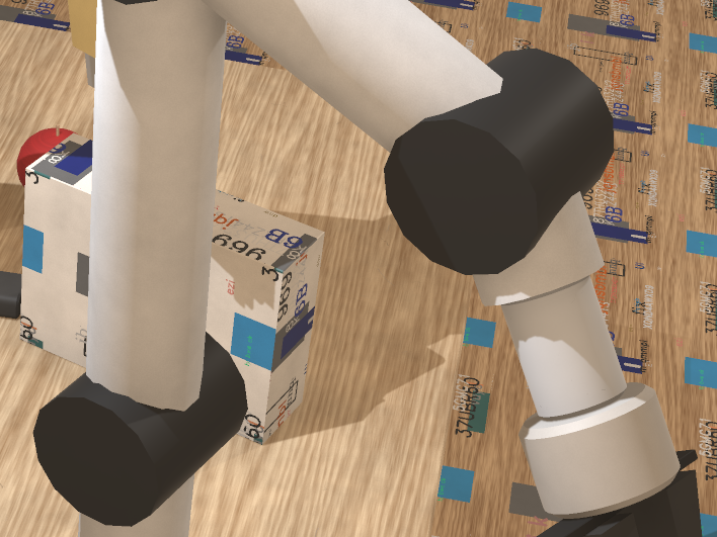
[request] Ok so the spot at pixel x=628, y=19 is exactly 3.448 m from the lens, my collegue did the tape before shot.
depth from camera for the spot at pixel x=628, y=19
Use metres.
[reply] 3.448
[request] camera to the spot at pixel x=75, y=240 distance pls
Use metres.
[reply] 1.487
